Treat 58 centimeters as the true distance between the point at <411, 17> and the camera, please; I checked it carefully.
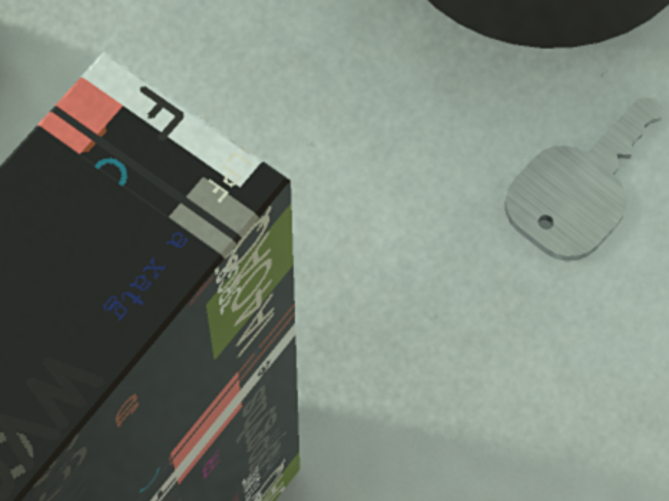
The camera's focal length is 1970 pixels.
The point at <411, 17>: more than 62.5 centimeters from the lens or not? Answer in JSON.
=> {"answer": false}
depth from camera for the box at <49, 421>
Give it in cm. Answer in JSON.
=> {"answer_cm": 33.7}
